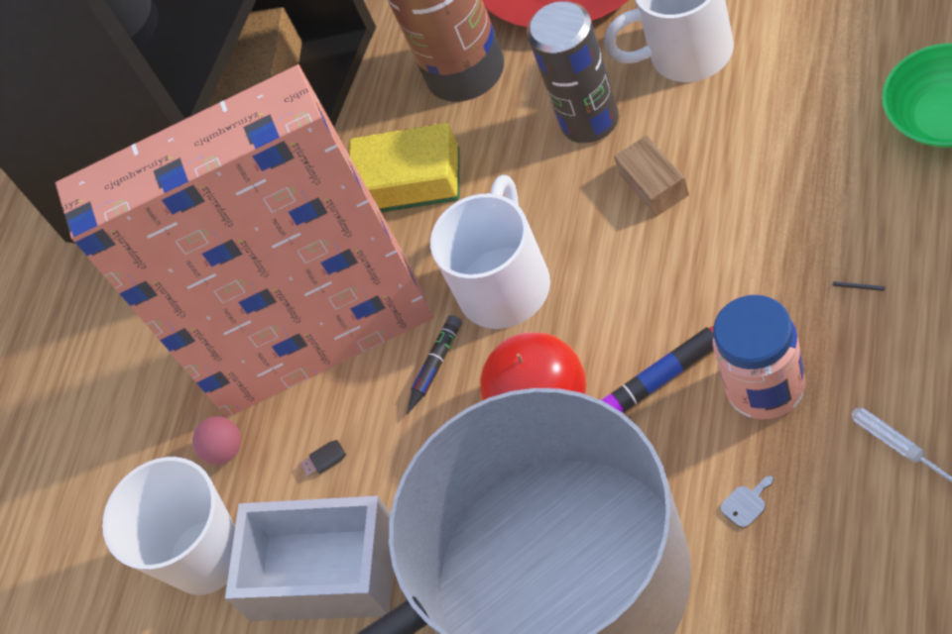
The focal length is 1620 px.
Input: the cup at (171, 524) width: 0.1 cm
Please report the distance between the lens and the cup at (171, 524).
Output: Somewhere near 1.3 metres.
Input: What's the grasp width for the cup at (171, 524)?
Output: I think there's been a mix-up: it looks like 0.1 metres, not 0.1 cm.
